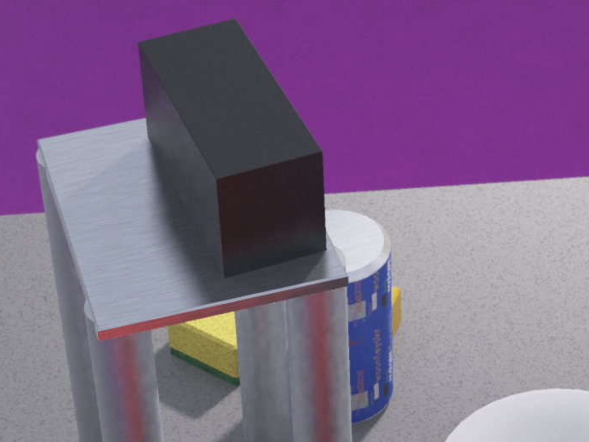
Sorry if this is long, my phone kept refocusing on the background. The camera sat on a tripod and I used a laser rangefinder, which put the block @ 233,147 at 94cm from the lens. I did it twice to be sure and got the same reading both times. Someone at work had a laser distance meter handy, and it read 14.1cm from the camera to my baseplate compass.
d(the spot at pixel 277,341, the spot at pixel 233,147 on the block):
23cm
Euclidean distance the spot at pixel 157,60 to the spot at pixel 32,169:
183.3cm
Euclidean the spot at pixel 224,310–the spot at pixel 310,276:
4.4cm
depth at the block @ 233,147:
94cm
